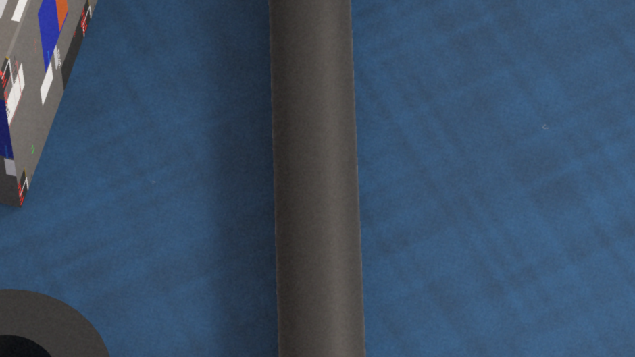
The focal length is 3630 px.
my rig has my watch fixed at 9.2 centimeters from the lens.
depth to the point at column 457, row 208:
108.1 centimeters.
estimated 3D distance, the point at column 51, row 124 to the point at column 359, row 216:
10.2 centimeters.
